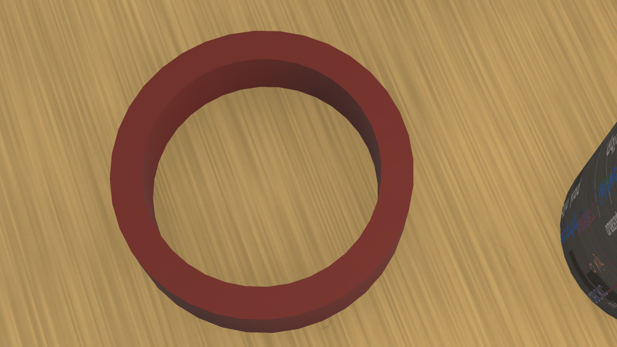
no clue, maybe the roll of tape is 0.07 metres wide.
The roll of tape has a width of 0.1 metres.
